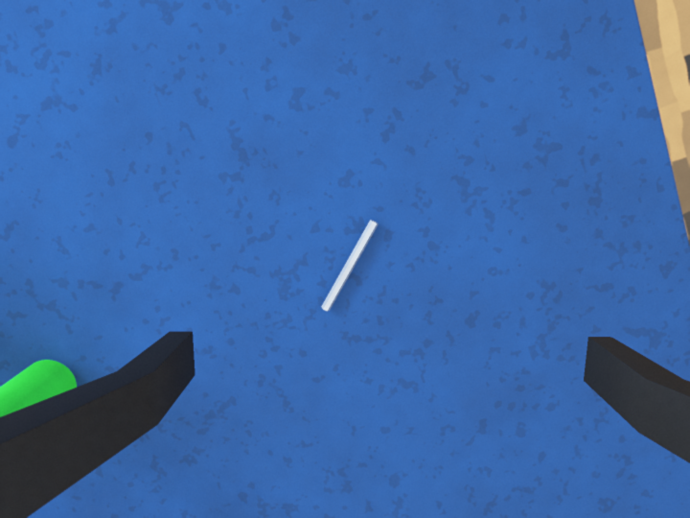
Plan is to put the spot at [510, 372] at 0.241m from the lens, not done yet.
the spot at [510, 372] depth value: 0.317m
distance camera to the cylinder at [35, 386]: 0.284m
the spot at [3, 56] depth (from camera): 0.27m
